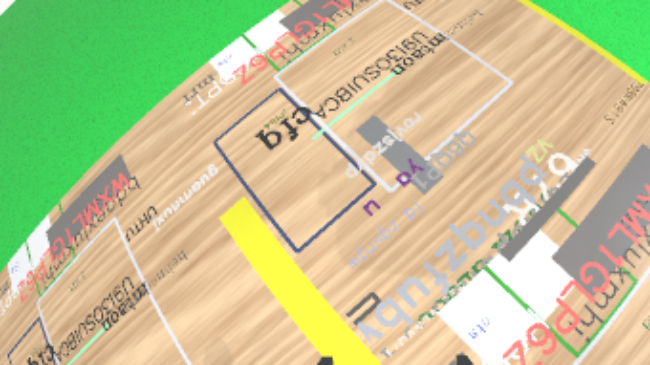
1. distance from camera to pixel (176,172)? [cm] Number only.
25.9
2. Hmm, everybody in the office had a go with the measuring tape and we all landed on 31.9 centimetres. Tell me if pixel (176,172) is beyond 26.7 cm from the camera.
Yes
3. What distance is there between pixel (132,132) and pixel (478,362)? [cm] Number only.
33.7
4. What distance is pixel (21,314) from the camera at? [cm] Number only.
31.2
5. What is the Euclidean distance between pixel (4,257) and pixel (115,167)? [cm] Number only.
248.5
